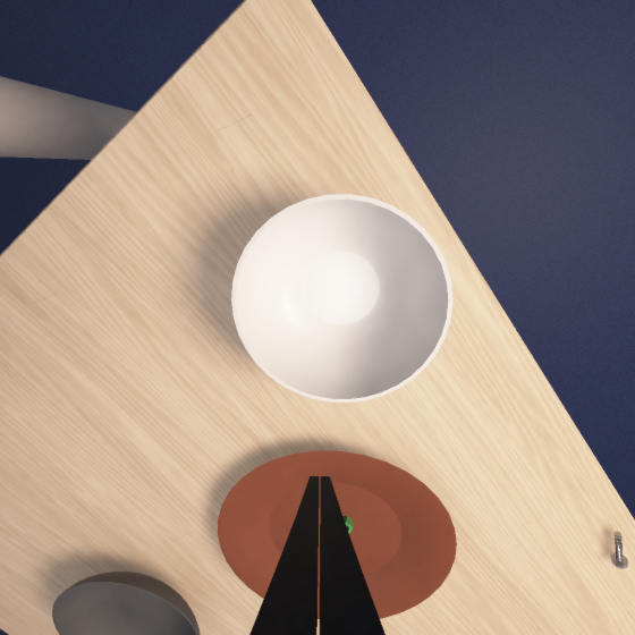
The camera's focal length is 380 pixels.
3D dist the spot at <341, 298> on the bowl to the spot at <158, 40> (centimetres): 116
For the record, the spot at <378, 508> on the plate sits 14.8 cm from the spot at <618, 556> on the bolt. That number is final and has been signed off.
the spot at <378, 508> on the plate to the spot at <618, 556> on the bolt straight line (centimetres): 14.8
